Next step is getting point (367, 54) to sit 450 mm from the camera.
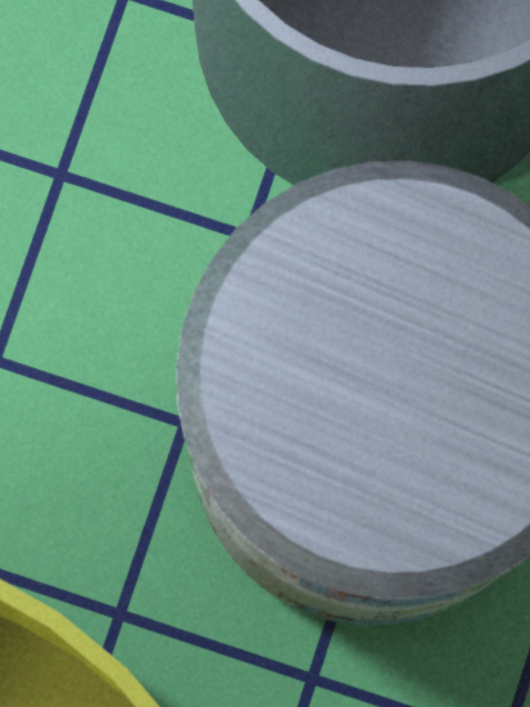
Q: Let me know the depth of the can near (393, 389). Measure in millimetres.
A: 447
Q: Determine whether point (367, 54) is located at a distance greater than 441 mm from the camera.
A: Yes.
